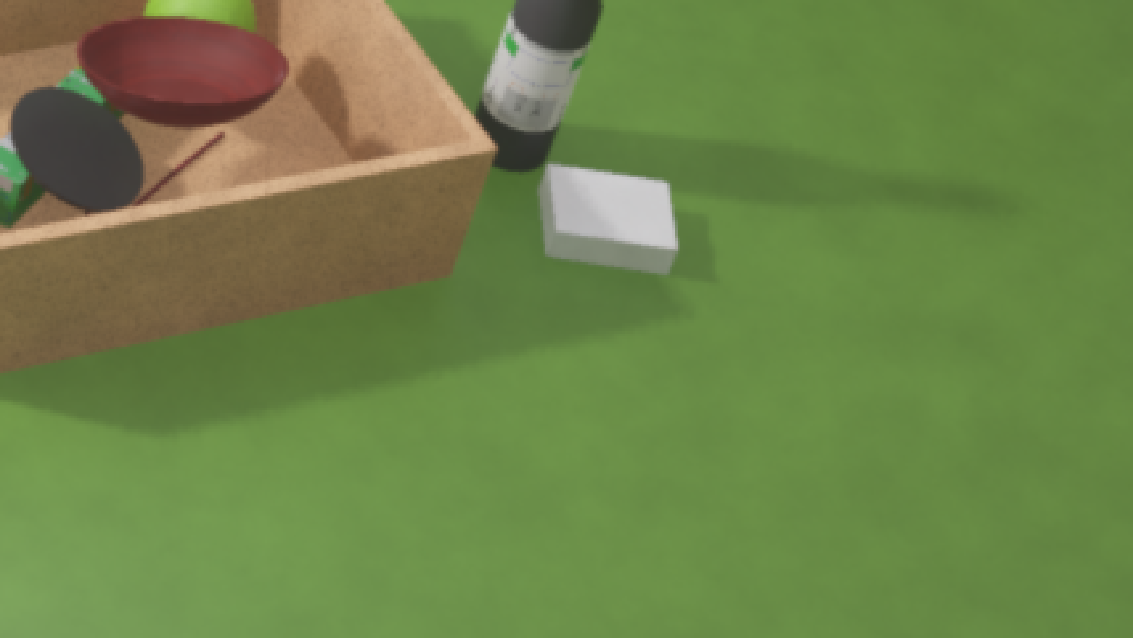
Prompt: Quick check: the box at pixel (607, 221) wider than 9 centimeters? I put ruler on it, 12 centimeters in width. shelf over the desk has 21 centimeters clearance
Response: Yes

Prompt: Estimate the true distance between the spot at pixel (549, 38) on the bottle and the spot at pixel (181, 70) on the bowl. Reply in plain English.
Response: 32 centimeters

